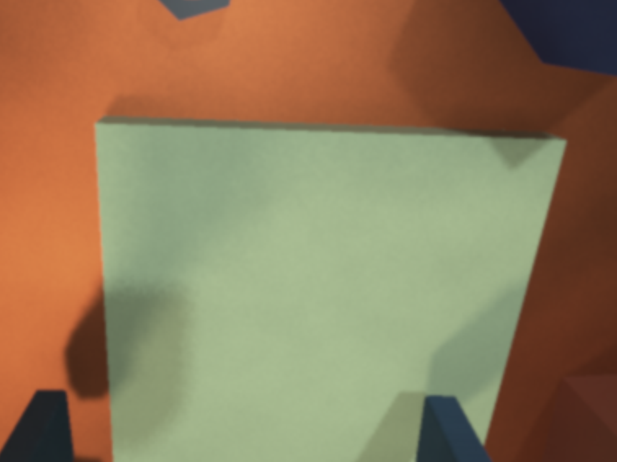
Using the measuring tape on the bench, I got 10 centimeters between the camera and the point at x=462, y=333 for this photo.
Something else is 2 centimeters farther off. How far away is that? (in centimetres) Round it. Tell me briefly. Going by the figure you gave, it's 12 centimeters.
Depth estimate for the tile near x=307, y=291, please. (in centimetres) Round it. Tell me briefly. The depth is 9 centimeters.
